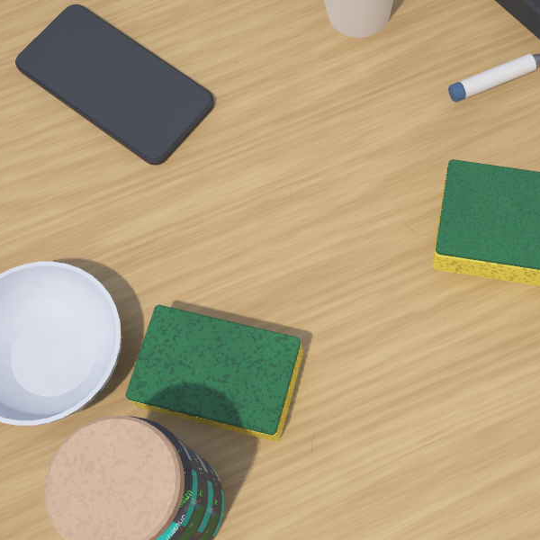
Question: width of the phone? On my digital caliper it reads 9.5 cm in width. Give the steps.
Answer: Physical size ≈ 9.5 cm (given)
No estimate is needed, so the answer is 9.5 cm.
